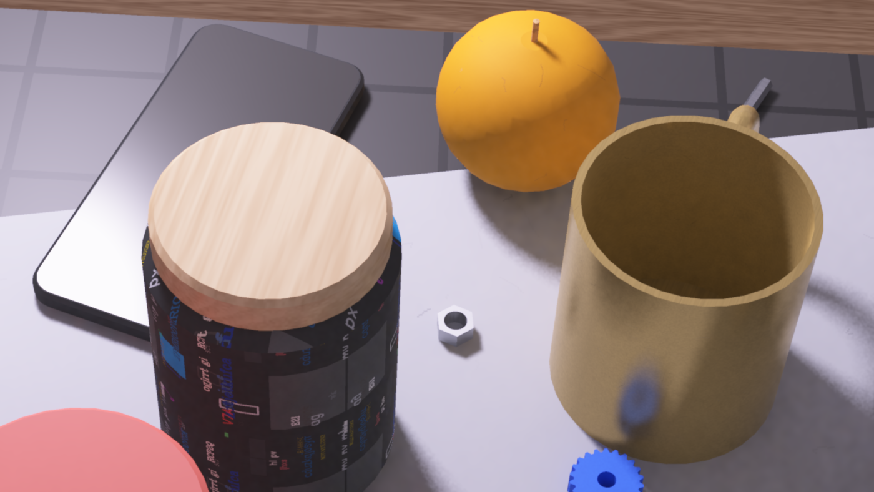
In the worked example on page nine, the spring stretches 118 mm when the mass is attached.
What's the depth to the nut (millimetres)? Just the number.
755
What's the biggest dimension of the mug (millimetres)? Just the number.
124
